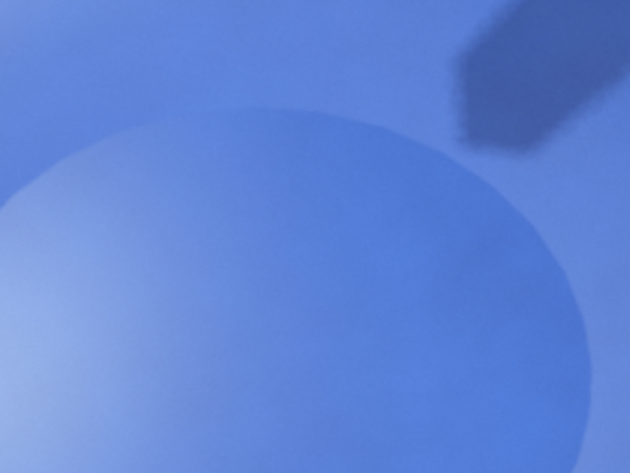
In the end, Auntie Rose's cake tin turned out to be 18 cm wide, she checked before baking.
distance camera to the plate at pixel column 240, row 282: 18 cm
